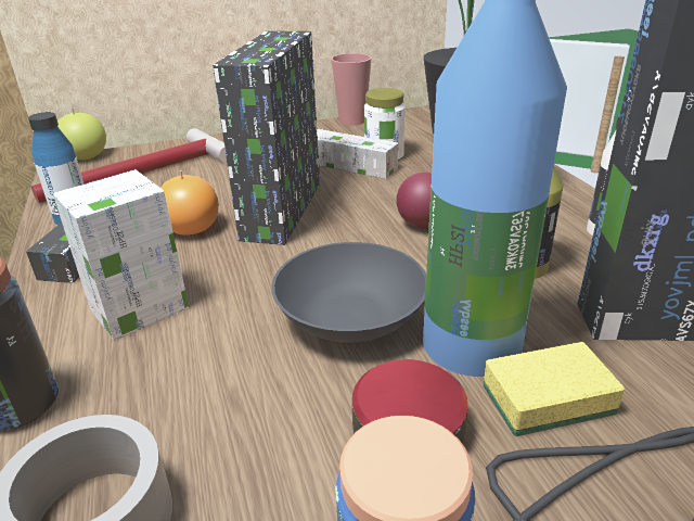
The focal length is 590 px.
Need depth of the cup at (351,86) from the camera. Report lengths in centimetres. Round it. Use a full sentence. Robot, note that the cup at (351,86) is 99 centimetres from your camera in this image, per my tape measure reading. The distance between the lens and the cup at (351,86) is 99 centimetres.
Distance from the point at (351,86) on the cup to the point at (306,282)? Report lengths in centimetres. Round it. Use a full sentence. The segment joining the point at (351,86) on the cup and the point at (306,282) has a length of 52 centimetres.
